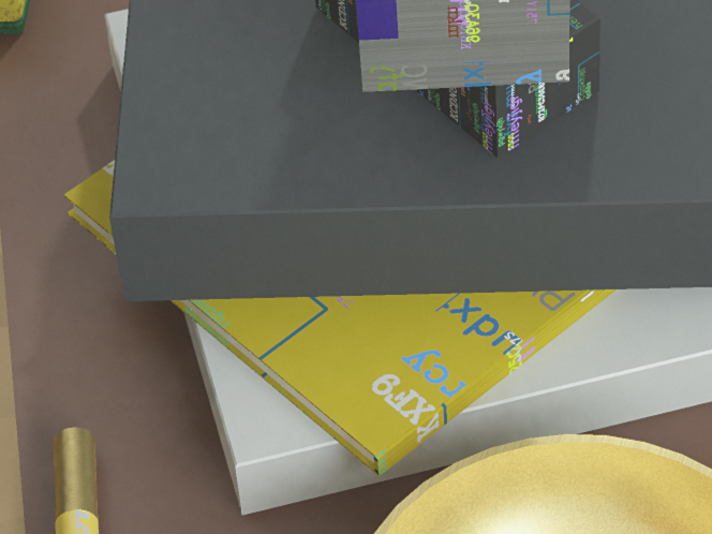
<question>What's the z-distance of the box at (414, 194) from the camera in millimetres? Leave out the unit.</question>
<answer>946</answer>
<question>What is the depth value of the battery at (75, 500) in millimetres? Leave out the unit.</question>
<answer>959</answer>
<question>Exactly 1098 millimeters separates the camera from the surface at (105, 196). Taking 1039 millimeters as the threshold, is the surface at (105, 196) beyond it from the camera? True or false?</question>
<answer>True.</answer>
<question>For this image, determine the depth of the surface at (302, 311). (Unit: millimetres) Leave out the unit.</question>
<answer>1056</answer>
